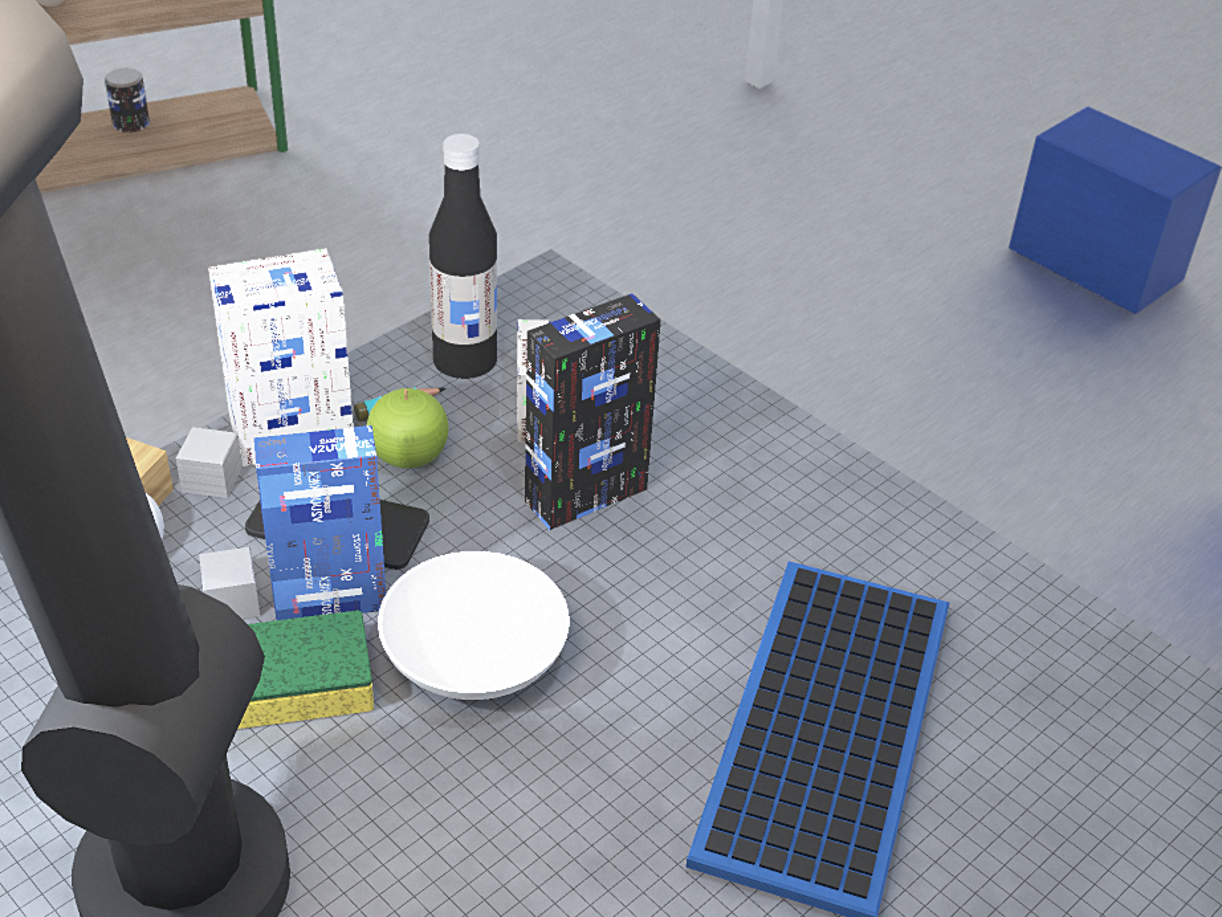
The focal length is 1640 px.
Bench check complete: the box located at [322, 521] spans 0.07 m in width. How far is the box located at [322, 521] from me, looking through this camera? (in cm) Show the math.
Actual span ≈ 7.0 cm (as stated)
Endpoints: (263, 530), (379, 517)
Span in the image = √((379 − 263)² + (530 − 517)²) = 117 px
Distance from the camera = focal length × actual span ÷ span in the image = 1640 × 7.0 ÷ 117 = 98.1 cm
